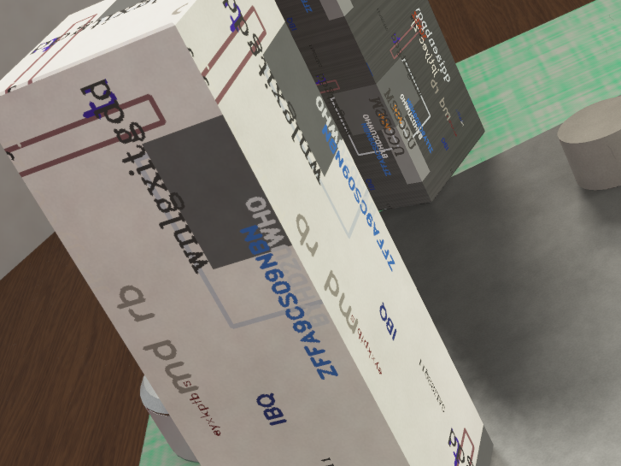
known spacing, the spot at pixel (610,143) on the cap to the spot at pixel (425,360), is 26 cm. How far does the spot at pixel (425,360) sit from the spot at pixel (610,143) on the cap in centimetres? 26
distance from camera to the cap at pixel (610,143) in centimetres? 74.1
